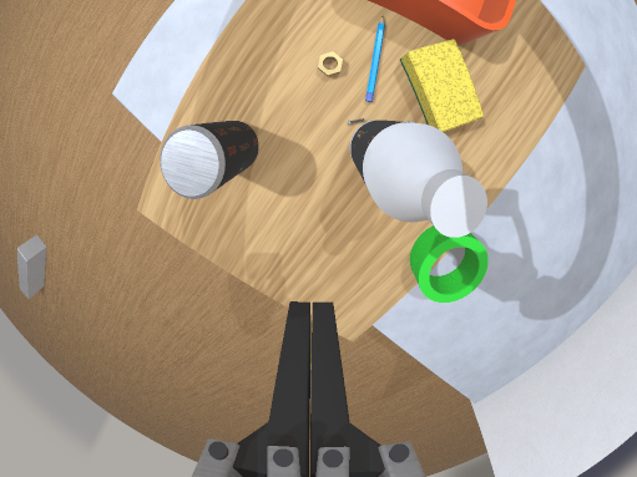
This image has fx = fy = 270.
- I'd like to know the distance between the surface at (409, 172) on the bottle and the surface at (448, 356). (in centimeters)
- Somewhere around 48.7 cm.
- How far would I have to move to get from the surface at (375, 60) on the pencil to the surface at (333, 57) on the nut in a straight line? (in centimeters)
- Roughly 4.8 cm.
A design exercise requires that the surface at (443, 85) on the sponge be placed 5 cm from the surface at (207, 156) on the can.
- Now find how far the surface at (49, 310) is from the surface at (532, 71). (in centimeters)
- They're about 316.7 cm apart.
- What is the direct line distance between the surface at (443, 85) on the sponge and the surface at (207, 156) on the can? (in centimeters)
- Roughly 24.8 cm in a straight line.
